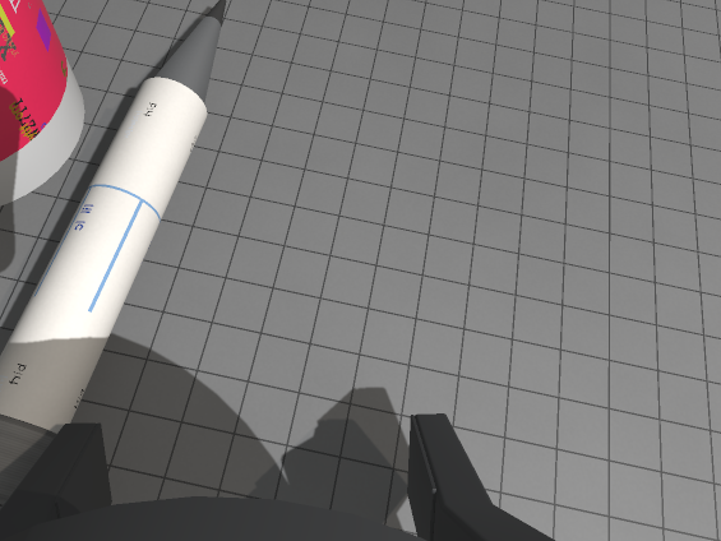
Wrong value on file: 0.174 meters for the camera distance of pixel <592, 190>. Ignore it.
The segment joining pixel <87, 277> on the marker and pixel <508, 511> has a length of 0.101 meters.
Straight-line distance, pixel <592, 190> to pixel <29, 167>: 0.146 meters.
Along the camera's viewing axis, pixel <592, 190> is 0.172 meters out.
